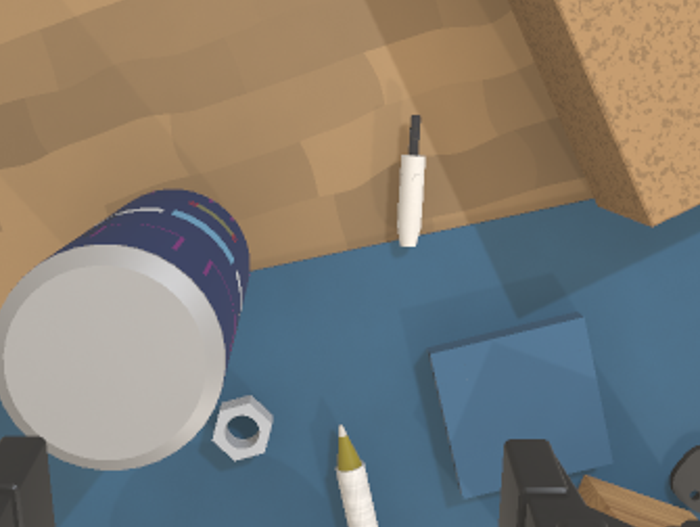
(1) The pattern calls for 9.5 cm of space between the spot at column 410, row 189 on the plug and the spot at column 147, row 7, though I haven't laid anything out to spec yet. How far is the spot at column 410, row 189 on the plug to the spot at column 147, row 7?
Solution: roughly 11 cm
